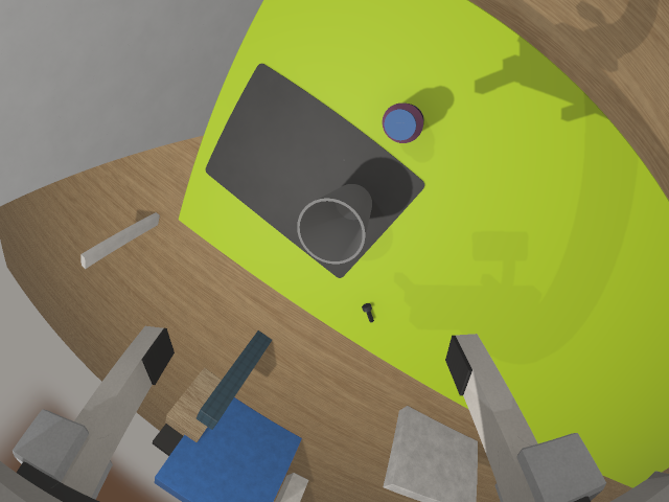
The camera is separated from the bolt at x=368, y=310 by 489 mm.
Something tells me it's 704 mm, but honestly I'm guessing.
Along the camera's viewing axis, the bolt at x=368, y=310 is 489 mm out.
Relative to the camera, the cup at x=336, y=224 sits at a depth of 419 mm.
